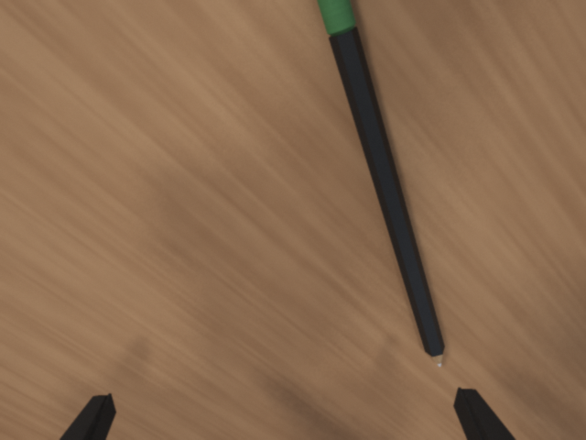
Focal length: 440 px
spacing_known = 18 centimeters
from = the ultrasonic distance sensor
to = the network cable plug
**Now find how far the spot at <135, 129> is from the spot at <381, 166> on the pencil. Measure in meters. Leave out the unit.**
0.074

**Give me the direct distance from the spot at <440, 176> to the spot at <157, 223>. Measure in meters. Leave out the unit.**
0.094

